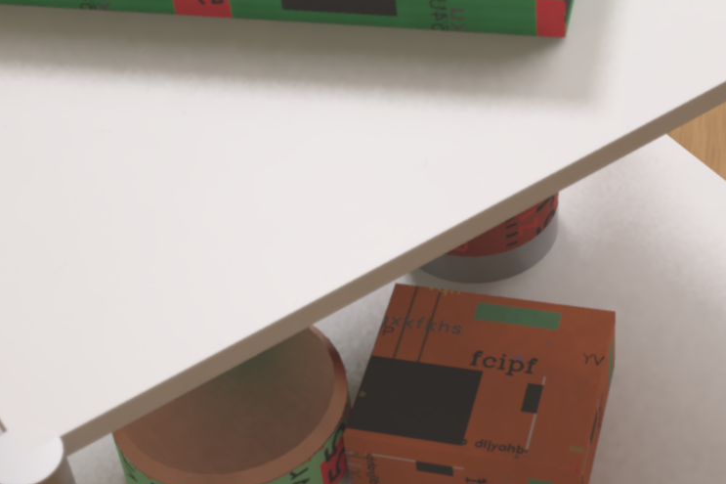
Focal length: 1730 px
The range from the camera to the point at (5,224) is 44 centimetres.
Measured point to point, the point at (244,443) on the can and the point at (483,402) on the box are 8 centimetres apart.
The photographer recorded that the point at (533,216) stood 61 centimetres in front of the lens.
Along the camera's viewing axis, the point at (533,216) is 61 centimetres out.
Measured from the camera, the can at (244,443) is 54 centimetres away.
